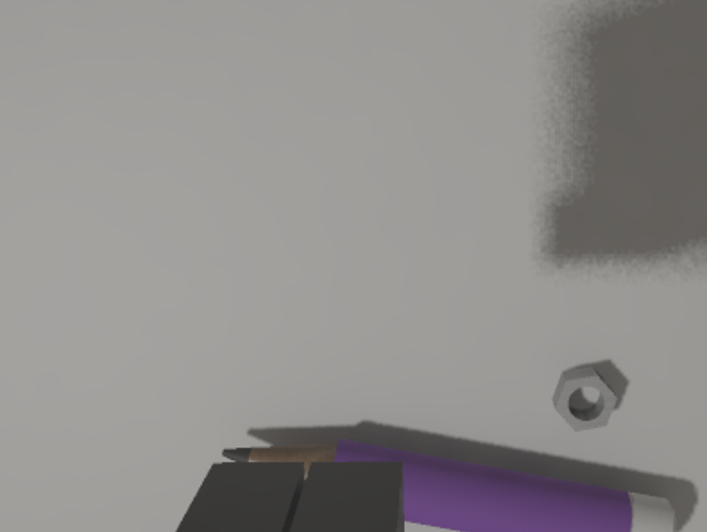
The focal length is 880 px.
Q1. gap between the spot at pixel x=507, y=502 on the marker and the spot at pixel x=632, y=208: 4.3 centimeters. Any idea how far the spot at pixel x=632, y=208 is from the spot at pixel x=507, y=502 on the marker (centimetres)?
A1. Straight line: 4.3 centimeters.

